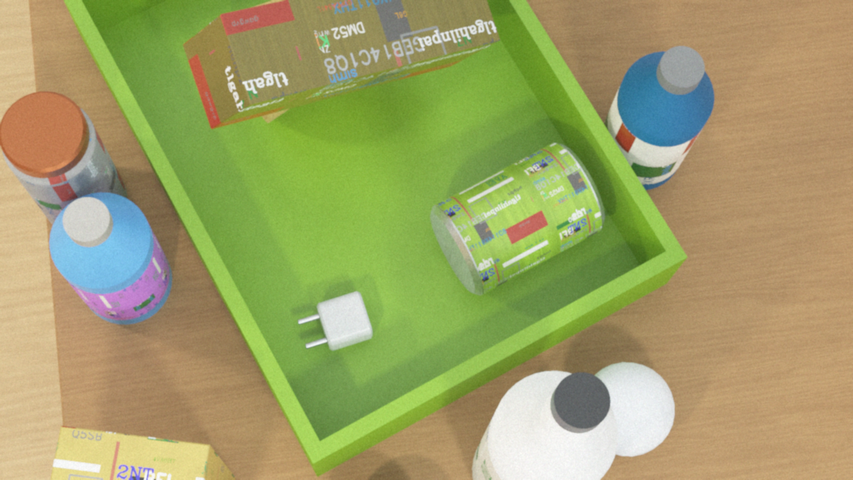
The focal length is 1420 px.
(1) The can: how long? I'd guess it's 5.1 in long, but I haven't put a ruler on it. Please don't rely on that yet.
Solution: About 4.8 in.
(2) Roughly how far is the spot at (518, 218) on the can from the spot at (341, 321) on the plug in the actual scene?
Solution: About 5.9 in.
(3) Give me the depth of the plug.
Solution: About 40.5 in.
